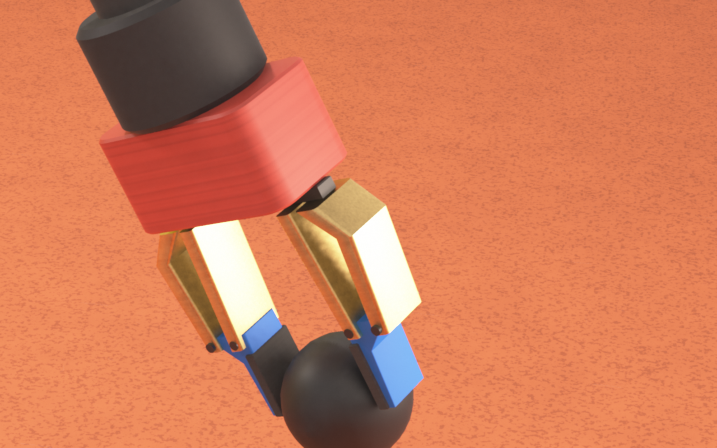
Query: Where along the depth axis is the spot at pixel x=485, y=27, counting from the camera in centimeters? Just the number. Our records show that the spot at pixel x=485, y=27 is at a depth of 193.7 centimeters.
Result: 193.7
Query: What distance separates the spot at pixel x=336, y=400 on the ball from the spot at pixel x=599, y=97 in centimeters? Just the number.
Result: 113.6
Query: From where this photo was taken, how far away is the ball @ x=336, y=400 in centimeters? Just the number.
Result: 59.8
